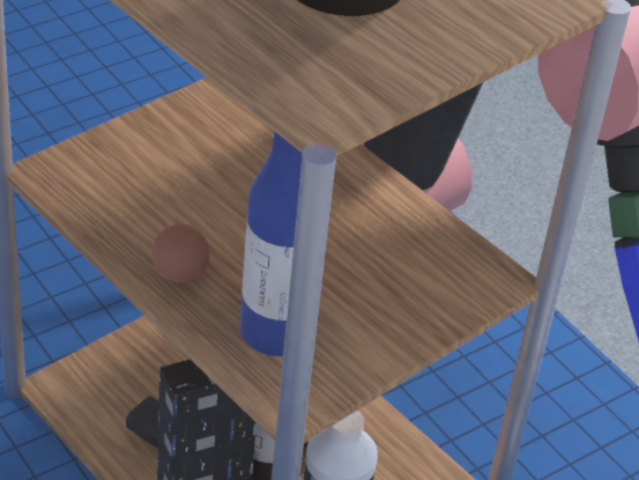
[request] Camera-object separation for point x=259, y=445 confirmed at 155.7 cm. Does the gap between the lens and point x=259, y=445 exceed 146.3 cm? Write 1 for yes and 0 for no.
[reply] 1
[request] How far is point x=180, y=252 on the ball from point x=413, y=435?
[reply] It comes to 43.5 cm.
